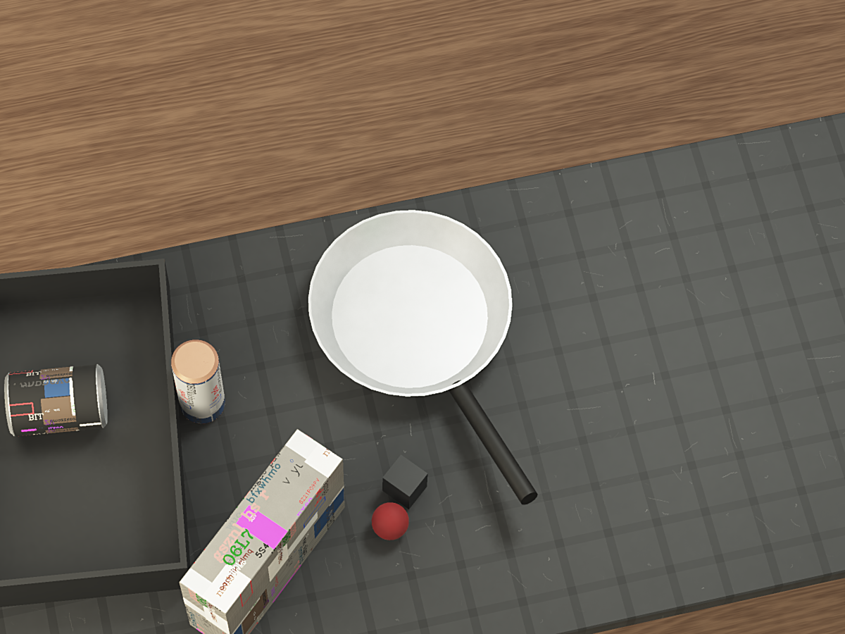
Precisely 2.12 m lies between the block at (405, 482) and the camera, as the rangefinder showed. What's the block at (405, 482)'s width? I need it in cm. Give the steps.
Depth = 212.0 cm (from the question)
Opposite edges: (388, 470), (421, 493)
Span in the image = √((421 - 388)² + (493 - 470)²) = 40 px
Focal length ≈ 2360 px
Actual span = depth × span in the image / focal length = 212.0 × 40 / 2360 = 3.6 cm
